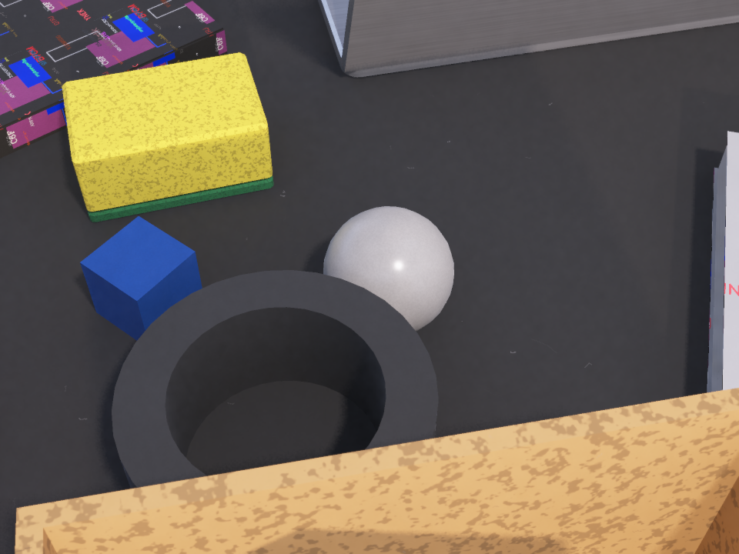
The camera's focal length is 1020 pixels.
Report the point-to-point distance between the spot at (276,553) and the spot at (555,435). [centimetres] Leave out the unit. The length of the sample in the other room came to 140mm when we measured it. 8.2
